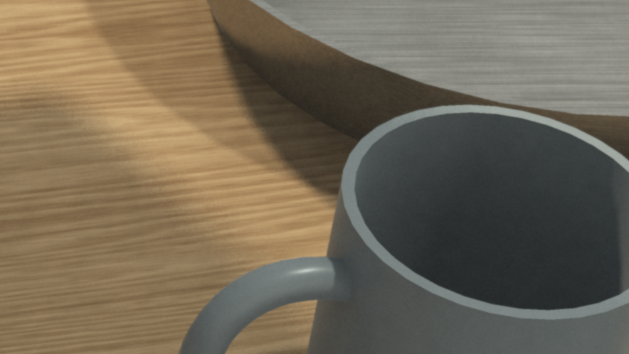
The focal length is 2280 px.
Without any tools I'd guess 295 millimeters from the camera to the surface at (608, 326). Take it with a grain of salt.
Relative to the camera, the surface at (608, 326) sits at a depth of 499 millimeters.
